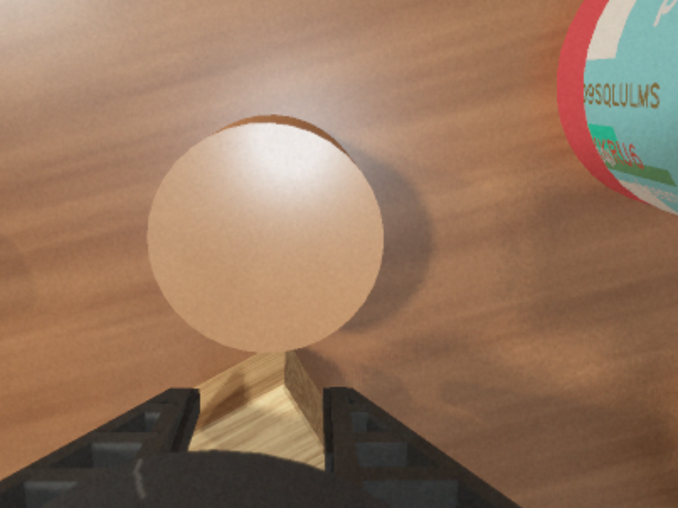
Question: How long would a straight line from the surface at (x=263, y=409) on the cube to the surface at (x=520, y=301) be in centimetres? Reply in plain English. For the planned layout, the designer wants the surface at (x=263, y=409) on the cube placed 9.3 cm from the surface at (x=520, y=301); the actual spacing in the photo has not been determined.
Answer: Straight-line distance, the surface at (x=263, y=409) on the cube to the surface at (x=520, y=301): 7 cm.

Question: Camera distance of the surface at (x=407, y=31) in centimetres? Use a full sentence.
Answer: Along the camera's viewing axis, the surface at (x=407, y=31) is 14.8 cm out.

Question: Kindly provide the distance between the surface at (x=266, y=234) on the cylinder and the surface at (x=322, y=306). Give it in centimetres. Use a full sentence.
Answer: Going straight from the surface at (x=266, y=234) on the cylinder to the surface at (x=322, y=306) covers 1.8 cm.

